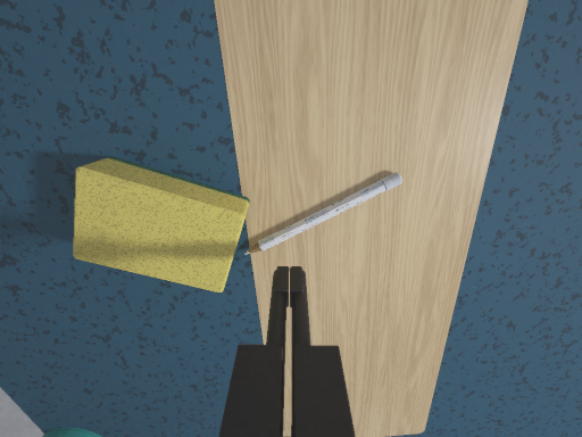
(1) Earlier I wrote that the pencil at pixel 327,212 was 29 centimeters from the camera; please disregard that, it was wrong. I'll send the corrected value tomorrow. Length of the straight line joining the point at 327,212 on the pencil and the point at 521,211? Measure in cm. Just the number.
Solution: 18.3
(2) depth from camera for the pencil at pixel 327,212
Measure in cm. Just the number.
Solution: 22.4
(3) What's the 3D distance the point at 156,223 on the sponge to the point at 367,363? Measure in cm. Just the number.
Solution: 28.5
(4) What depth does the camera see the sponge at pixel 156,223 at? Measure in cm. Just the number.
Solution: 18.9
